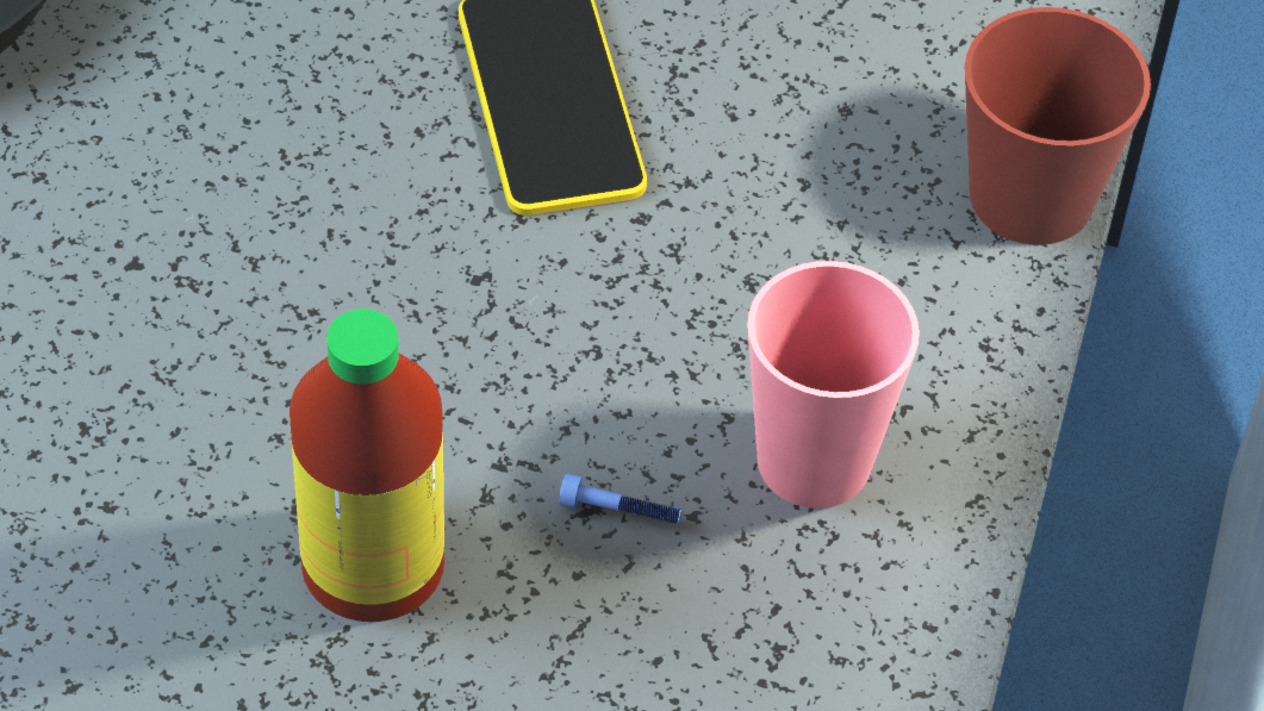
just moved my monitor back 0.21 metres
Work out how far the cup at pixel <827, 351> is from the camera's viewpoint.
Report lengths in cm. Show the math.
Real size ≈ 7.0 cm
Opposite edges: (753, 389), (905, 378)
Apparent size = √((905 - 753)² + (389 - 378)²) = 152 px
Focal length ≈ 3190 px
Depth = focal length × real size / apparent size = 3190 × 7.0 / 152 = 146.9 cm
